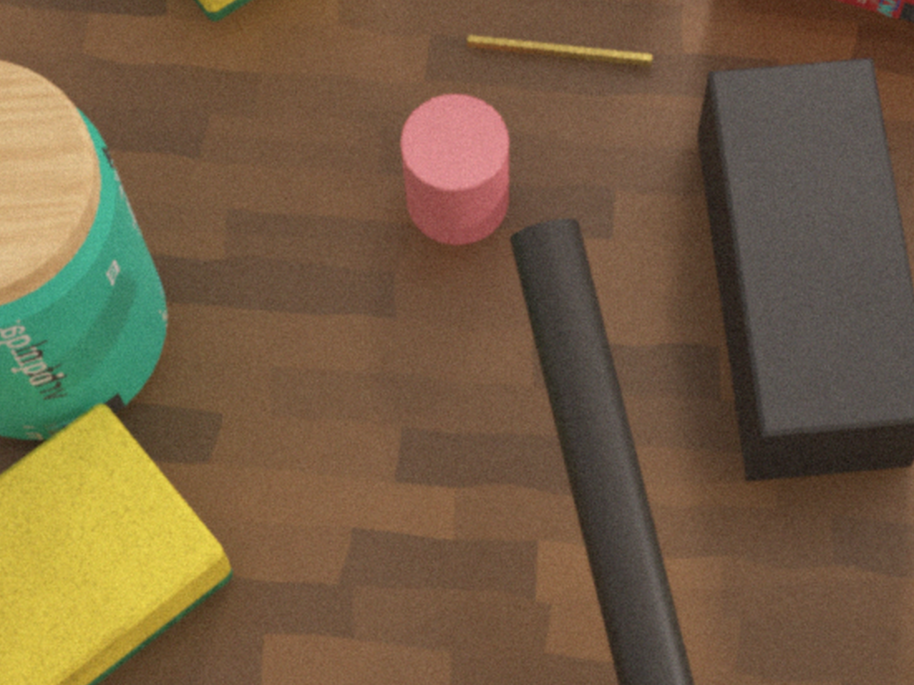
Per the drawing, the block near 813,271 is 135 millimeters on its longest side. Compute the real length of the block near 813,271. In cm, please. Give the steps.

Real span ≈ 13.5 cm (your figure)
So the length is 13.5 cm.
